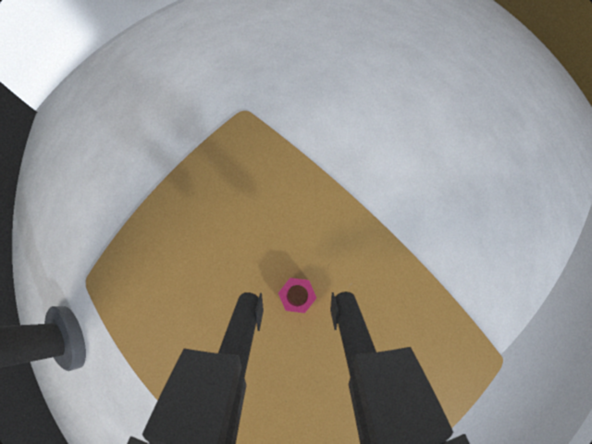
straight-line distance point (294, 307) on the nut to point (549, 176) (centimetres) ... 43.1
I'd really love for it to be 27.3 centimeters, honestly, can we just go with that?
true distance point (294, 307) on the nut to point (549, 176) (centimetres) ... 43.1
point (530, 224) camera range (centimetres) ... 18.3
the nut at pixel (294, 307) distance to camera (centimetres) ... 16.4
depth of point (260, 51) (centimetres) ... 25.7
